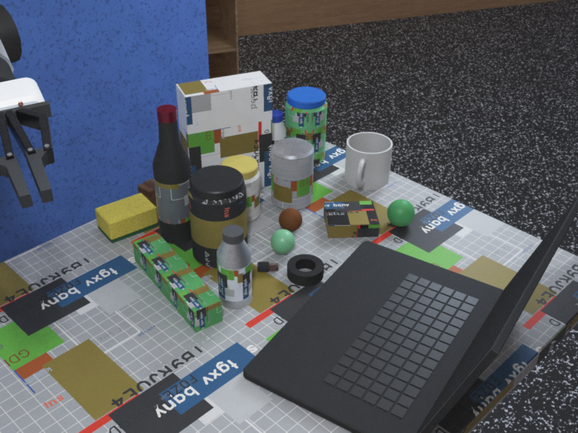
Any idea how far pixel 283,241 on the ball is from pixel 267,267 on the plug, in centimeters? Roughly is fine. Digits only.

5

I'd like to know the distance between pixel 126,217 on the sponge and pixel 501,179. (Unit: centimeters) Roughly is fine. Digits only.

209

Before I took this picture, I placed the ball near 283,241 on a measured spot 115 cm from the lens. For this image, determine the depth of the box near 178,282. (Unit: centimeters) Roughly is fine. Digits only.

105

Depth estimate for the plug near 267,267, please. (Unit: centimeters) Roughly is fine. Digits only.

113

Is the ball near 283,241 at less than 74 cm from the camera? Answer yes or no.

No

